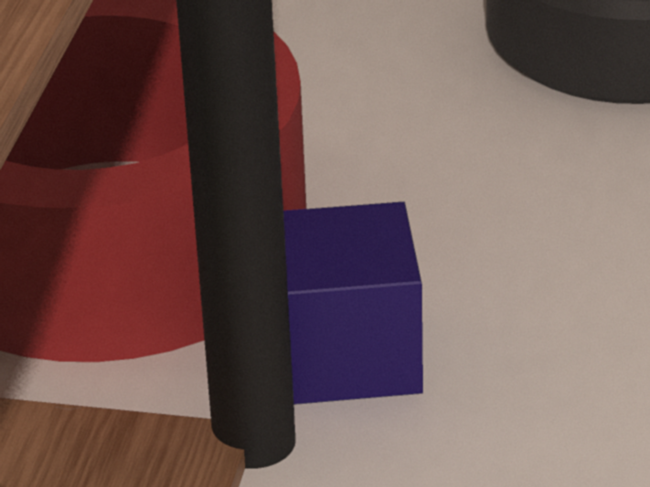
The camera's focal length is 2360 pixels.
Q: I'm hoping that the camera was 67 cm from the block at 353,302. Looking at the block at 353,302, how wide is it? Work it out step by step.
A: Depth ≈ 57.3 cm
Edge pixels: (289, 306), (421, 298)
Size in the image = √((421 − 289)² + (306 − 298)²) = 132 px
Physical size = depth × size in the image / focal length = 57.3 × 132 / 2360 = 3.2 cm
